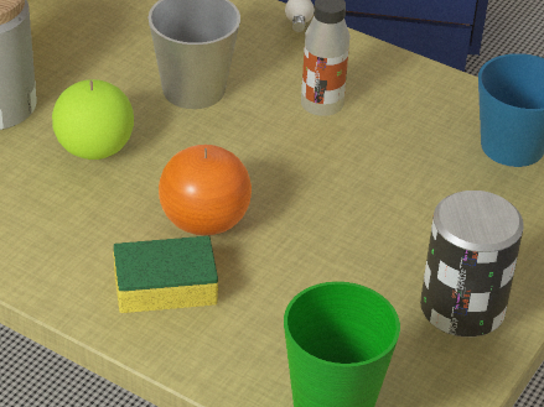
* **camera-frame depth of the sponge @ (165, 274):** 1.3 m
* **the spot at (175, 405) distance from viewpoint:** 1.2 m
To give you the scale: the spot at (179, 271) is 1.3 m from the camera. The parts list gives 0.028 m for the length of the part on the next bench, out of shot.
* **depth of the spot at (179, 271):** 1.3 m
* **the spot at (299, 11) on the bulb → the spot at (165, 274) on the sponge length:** 0.4 m
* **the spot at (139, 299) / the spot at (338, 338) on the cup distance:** 0.2 m
